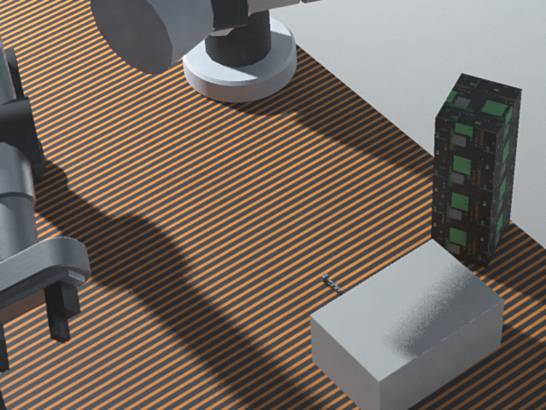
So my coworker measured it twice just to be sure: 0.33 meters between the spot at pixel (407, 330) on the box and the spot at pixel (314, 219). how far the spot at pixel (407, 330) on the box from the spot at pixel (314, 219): 0.33 meters.
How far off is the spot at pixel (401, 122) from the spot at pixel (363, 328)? About 1.31 meters.
